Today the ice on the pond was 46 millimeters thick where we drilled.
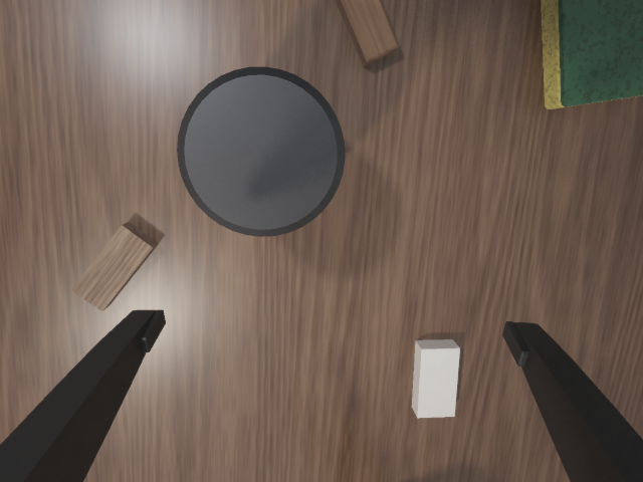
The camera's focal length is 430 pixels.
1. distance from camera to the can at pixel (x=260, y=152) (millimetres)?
The distance between the lens and the can at pixel (x=260, y=152) is 187 millimeters.
